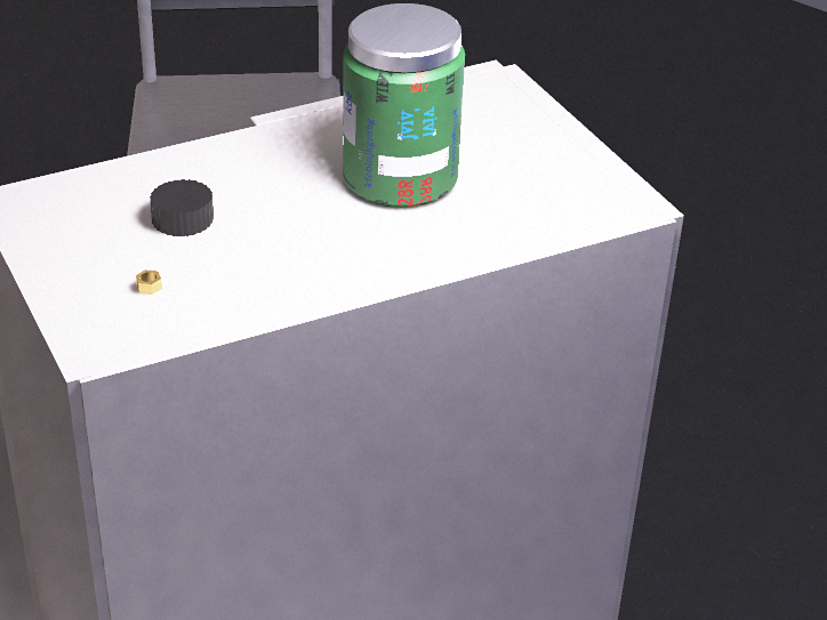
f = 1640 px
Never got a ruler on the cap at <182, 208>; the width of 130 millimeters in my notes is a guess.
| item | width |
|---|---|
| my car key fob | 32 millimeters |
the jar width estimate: 82 millimeters.
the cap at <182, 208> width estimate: 43 millimeters.
